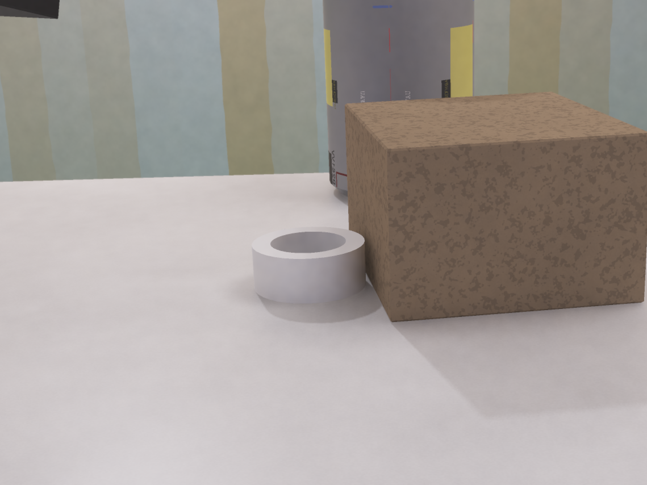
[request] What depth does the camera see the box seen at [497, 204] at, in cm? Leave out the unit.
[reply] 38.3
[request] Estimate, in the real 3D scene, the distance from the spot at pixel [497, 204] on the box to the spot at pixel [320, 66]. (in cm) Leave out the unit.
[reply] 324.6
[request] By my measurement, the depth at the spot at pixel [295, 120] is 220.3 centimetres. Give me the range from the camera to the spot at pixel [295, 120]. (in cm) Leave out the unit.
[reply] 220.3
